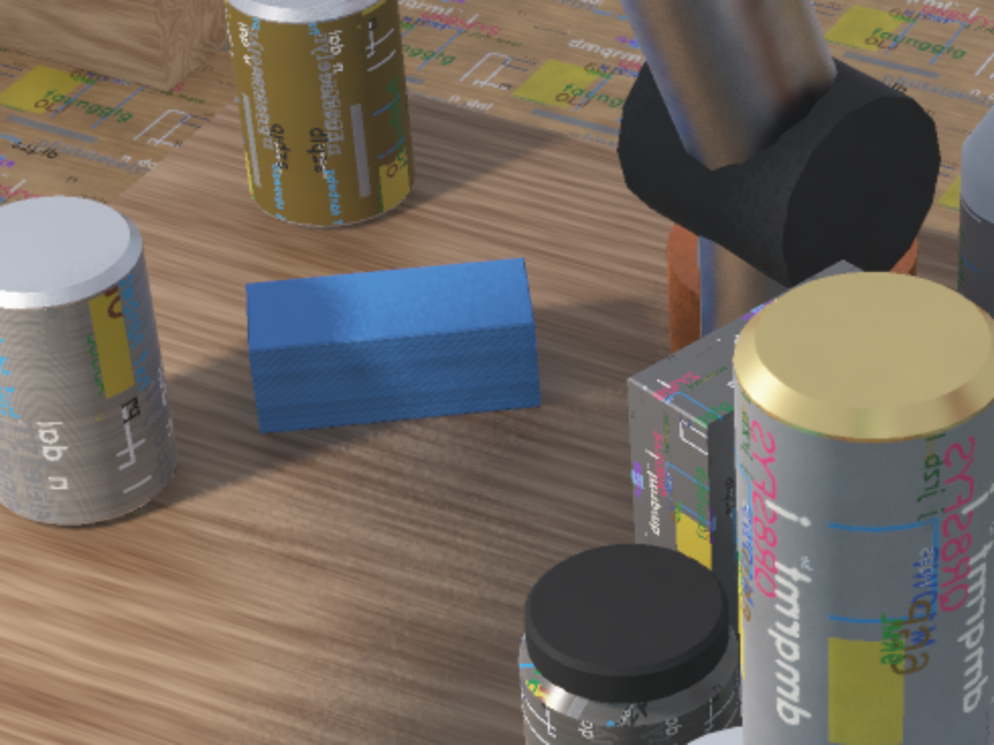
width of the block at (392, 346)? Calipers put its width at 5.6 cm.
5.6 cm

